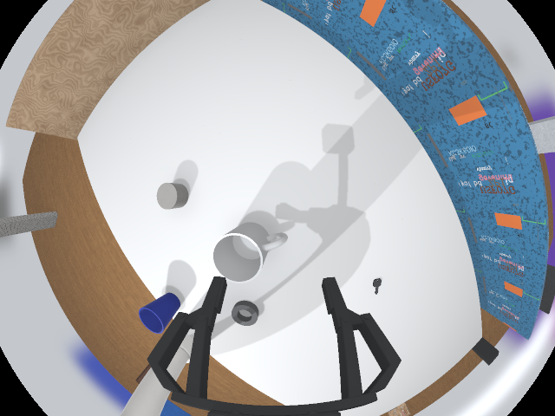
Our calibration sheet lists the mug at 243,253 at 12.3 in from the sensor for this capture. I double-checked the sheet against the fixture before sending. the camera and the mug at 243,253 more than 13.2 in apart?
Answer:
no
